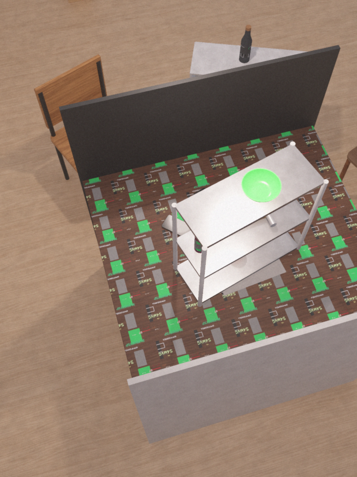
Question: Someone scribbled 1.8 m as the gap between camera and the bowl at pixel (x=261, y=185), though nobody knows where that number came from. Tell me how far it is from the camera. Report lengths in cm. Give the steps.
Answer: Real span ≈ 13.7 cm
Opposite edges: (241, 185), (281, 185)
Span in the image = 281 − 241 = 40 px
Focal length ≈ 550 px
Distance from the camera = focal length × real span / span in the image = 550 × 13.7 / 40 = 188.4 cm
